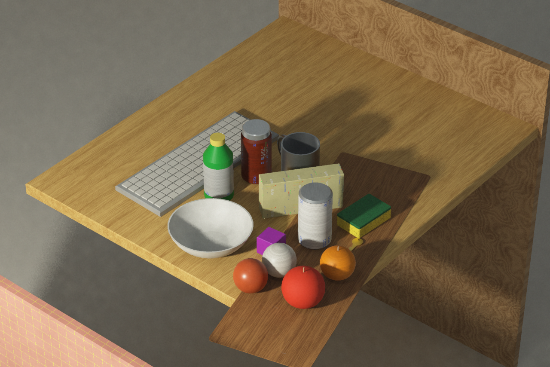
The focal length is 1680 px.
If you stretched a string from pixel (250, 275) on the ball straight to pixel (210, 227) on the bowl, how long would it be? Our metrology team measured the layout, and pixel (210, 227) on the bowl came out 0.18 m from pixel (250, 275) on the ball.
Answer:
0.18 m.
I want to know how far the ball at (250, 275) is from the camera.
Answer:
2.49 m.
